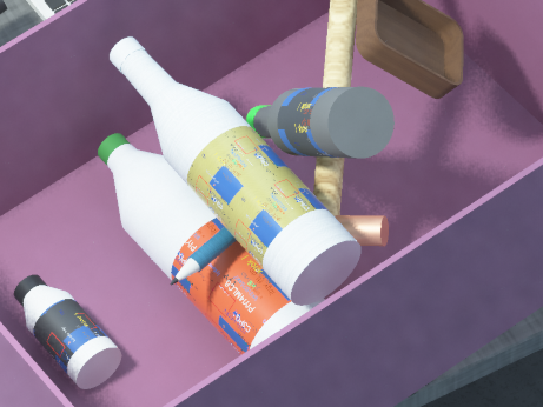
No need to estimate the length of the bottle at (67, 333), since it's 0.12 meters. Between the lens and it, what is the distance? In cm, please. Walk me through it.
True size = 12.0 cm, as given
Edge pixels: (21, 280), (108, 378)
Size in the image = sqrt((108 - 21)**2 + (378 - 280)**2) = 131 px
Focal length ~ 2800 px
Depth = focal length * true size / size in the image = 2800 * 12.0 / 131 = 256.5 cm
